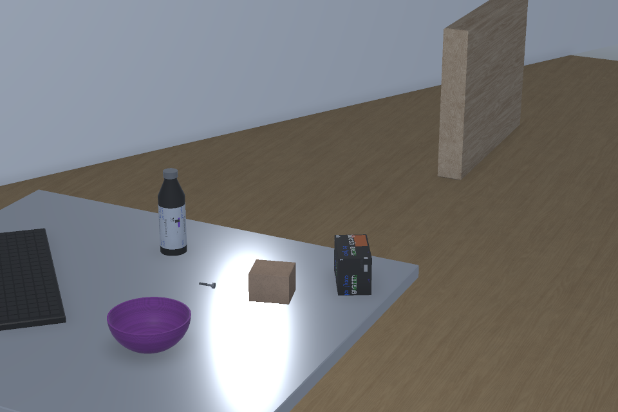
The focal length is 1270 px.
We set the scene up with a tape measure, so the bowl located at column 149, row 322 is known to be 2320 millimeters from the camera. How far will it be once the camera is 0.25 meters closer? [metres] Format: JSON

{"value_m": 2.07}

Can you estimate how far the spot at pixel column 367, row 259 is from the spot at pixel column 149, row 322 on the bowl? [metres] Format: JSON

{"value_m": 0.44}

